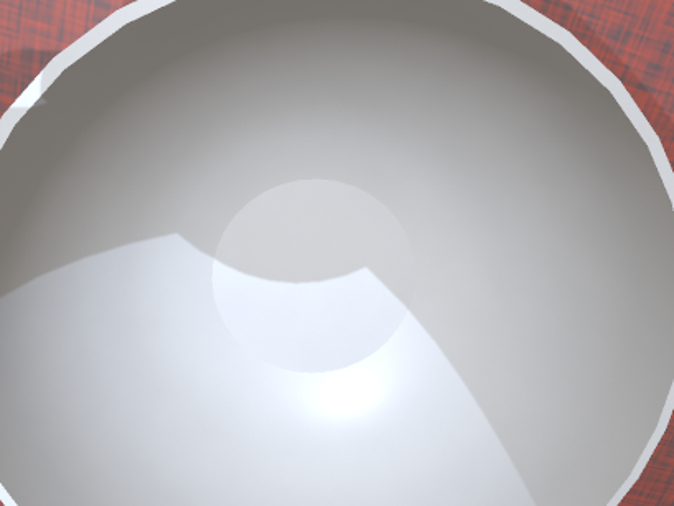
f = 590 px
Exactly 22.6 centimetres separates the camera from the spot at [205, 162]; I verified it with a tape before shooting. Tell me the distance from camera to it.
22.6 centimetres
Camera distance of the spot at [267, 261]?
25 centimetres
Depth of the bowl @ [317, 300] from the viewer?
25.7 centimetres
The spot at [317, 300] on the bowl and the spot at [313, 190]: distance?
4.8 centimetres
